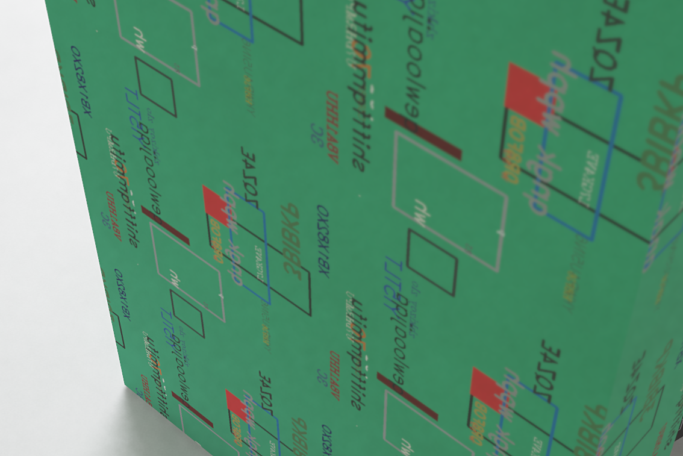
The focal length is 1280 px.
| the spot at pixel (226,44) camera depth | 30.9 cm |
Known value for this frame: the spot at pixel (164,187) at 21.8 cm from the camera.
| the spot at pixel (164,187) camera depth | 21.8 cm |
